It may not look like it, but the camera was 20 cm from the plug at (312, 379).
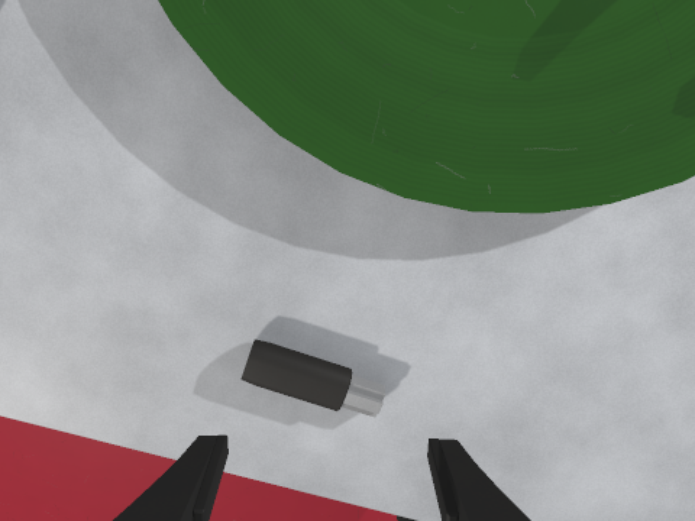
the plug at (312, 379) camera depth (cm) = 20
